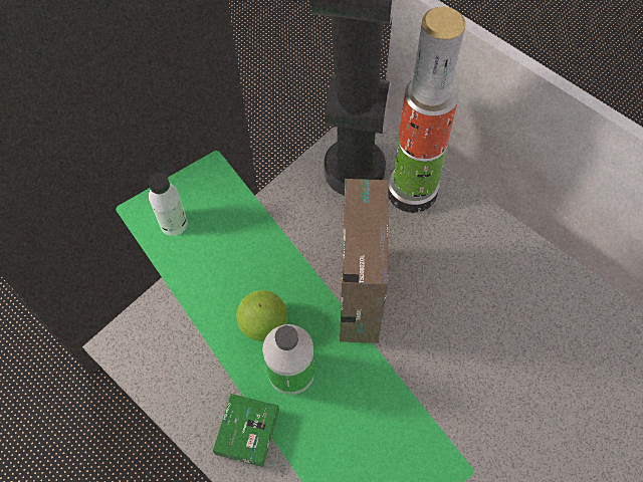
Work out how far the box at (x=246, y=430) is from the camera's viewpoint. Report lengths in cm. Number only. 101.5
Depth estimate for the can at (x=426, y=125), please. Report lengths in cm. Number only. 101.1
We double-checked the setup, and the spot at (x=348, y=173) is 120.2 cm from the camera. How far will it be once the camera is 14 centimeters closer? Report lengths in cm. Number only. 106.2
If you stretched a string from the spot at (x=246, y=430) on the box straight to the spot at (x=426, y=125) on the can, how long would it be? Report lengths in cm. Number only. 49
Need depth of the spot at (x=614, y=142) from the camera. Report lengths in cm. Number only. 106.2
